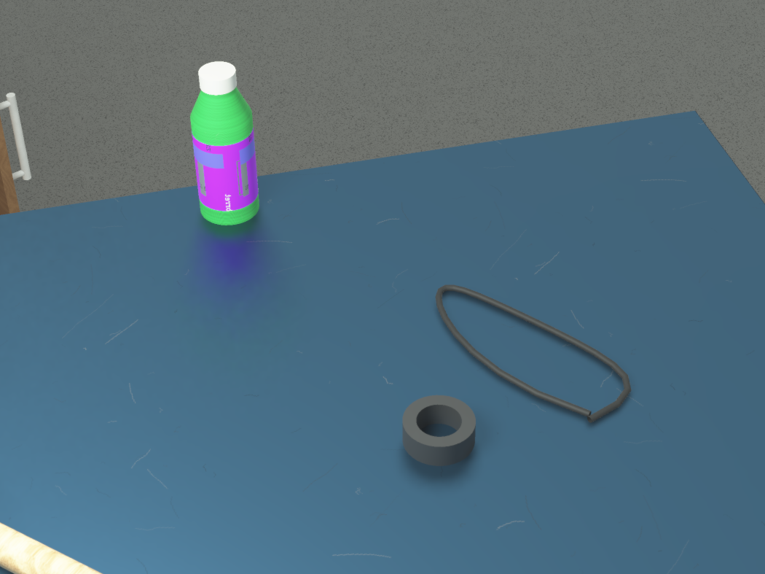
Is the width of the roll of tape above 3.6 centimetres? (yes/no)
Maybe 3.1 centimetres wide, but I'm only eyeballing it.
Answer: yes
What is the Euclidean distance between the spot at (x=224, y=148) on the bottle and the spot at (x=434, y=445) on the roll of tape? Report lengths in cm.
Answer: 32.8 centimetres
